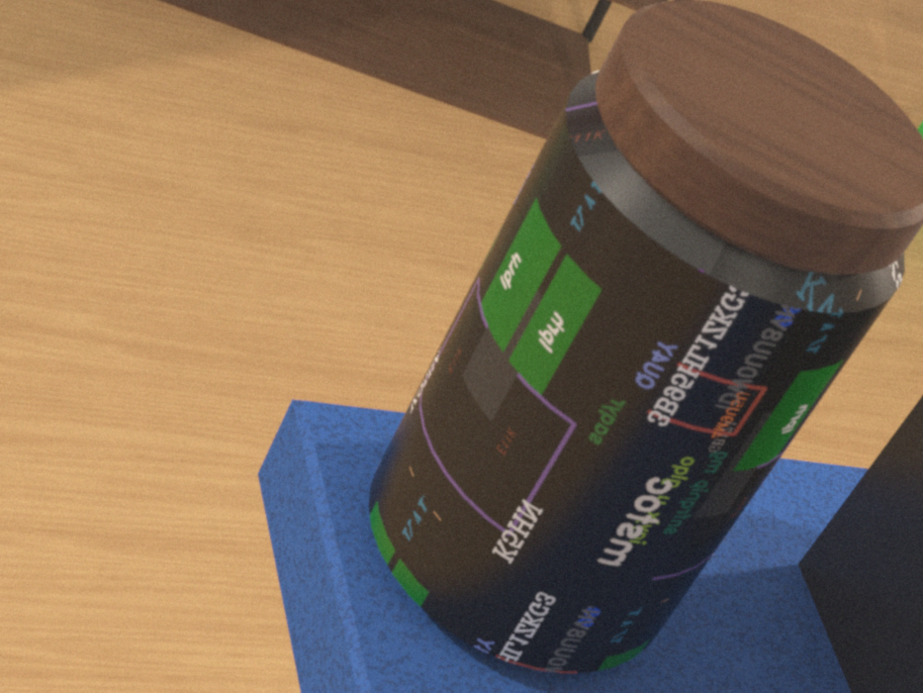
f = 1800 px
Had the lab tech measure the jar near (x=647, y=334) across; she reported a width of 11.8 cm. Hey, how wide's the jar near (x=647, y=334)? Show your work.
Real size ~ 11.8 cm, as given
There's nothing to calculate: the width is 11.8 cm.
